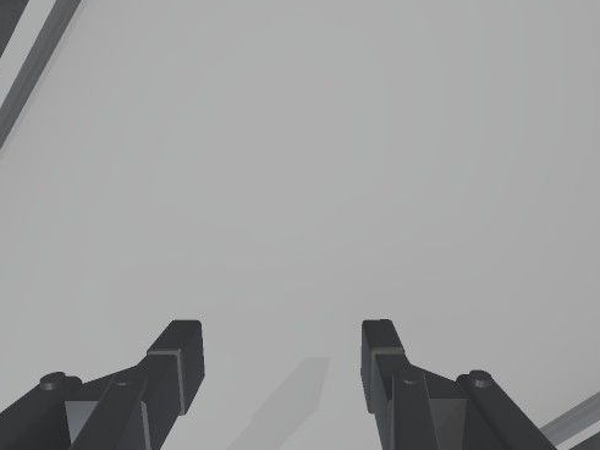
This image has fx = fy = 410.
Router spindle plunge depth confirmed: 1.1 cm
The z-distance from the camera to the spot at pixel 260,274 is 13.1 cm.
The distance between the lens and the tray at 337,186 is 11.8 cm.
